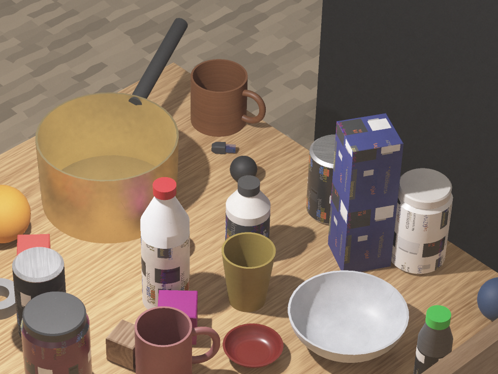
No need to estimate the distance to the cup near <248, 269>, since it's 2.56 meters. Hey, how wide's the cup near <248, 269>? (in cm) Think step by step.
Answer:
Distance from the camera: about 256.0 cm (your figure)
Endpoints: (223, 267), (270, 276)
Size in pixels = sqrt((270 - 223)^2 + (276 - 267)^2) = 48 px
Focal length: about 1690 px
Actual size = distance from the camera * size in pixels / focal length = 256.0 * 48 / 1690 = 7.3 cm
